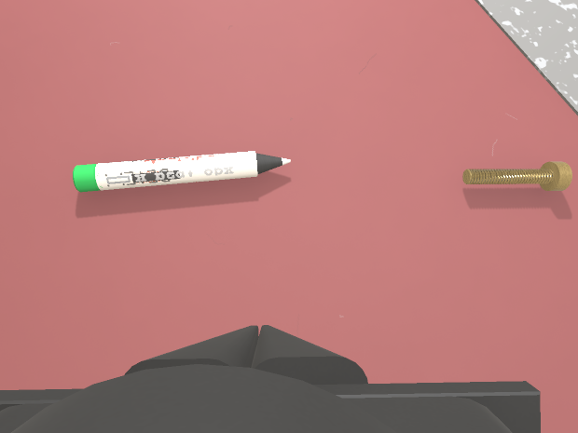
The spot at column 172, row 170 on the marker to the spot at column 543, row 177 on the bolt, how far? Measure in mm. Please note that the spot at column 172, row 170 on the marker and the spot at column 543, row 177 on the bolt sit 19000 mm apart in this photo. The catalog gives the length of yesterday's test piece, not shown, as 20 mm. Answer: It looks closer to 230 mm, so I'd double-check that 19000 mm.
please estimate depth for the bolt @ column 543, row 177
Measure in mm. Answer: 260 mm
